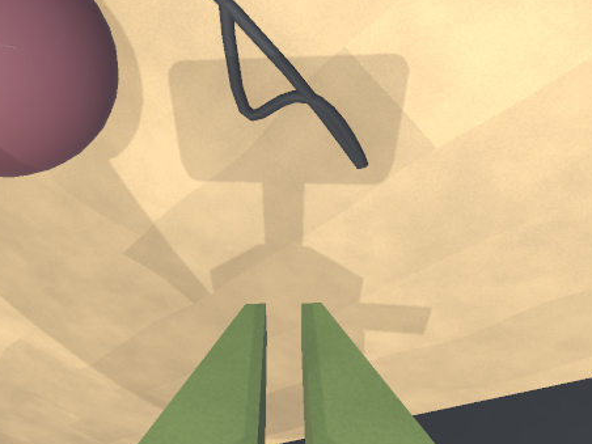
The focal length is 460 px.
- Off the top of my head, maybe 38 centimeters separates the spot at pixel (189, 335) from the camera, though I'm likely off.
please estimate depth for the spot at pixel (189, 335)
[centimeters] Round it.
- 29 centimeters
